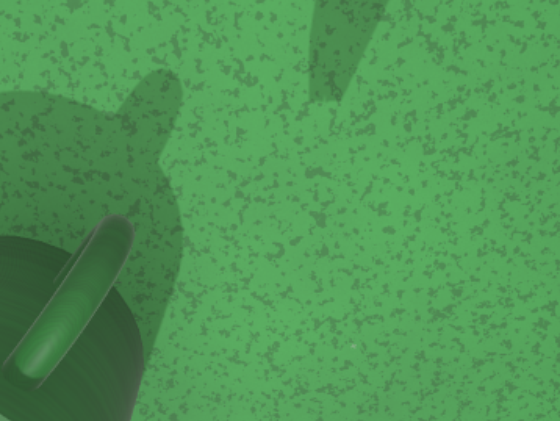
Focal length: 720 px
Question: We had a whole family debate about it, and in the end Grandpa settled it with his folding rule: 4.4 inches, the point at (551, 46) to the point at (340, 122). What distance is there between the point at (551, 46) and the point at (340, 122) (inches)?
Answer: 4.4 inches

